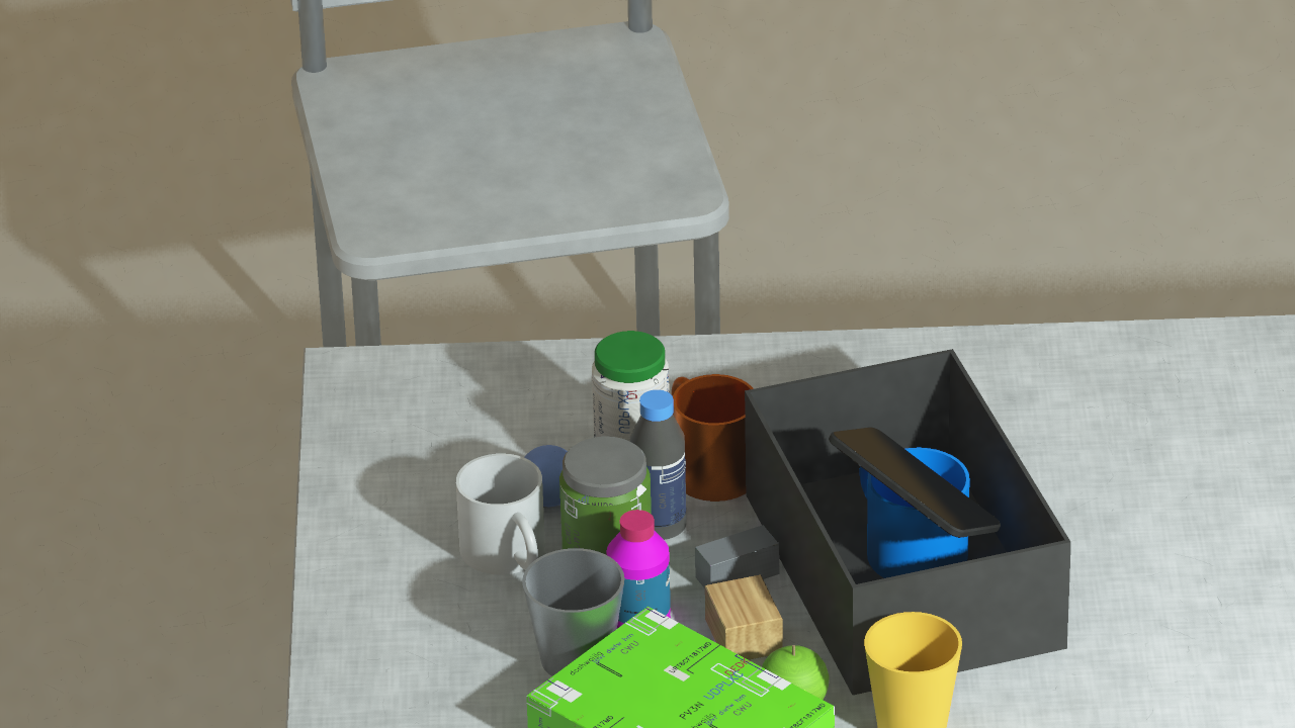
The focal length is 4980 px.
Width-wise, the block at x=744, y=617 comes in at 0.06 metres.
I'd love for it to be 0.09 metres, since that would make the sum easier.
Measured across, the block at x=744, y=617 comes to 0.06 metres.
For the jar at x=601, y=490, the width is 0.08 metres.
